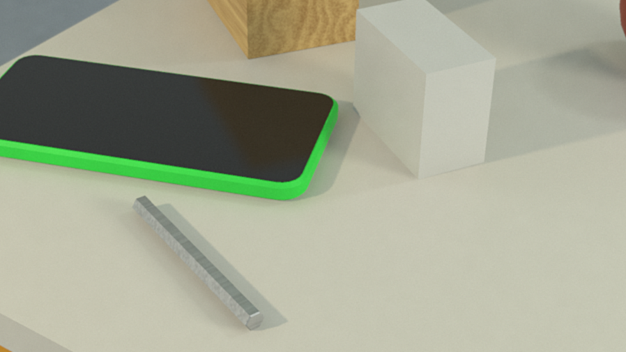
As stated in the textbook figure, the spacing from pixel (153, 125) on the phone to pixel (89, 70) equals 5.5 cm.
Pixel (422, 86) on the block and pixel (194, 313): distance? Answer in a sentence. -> Going straight from pixel (422, 86) on the block to pixel (194, 313) covers 12 cm.
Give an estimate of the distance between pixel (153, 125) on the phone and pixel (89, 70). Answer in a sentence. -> Taking depth into account, pixel (153, 125) on the phone and pixel (89, 70) are 5.5 cm apart.
